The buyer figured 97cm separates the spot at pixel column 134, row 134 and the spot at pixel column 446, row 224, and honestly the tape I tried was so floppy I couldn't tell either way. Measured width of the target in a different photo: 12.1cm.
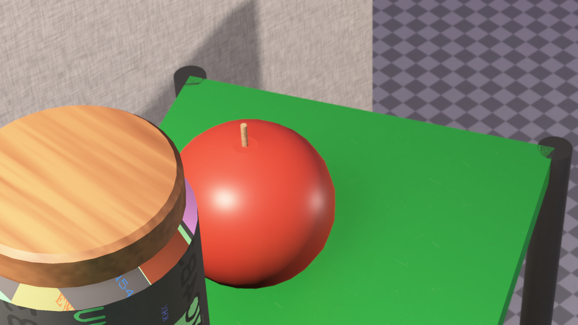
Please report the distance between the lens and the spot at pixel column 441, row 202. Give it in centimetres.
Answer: Roughly 66cm.
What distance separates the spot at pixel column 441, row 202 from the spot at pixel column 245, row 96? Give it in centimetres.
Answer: Approximately 11.3cm.
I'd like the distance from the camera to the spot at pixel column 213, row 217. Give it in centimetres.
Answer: The depth is 58.6cm.
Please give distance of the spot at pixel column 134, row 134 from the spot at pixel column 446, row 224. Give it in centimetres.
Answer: Straight line: 19.1cm.
